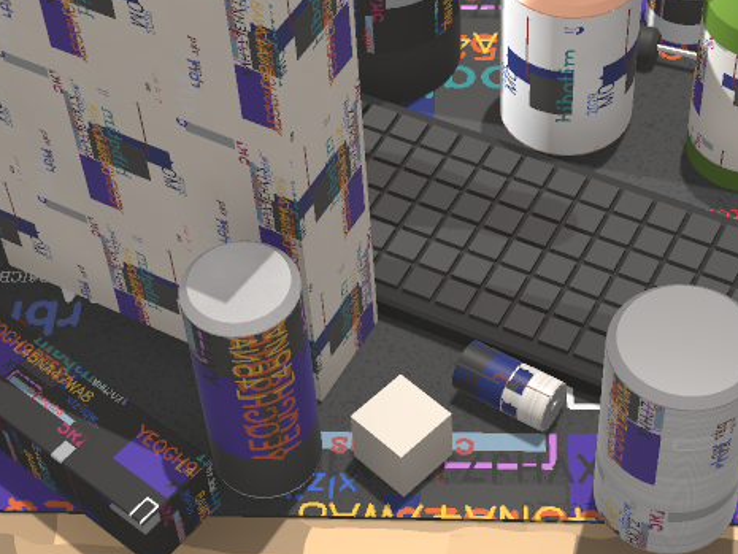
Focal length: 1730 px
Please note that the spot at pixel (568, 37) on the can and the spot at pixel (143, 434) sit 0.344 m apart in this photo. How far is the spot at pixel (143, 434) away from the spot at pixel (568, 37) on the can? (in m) 0.344 m
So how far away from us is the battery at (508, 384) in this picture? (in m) 0.963 m
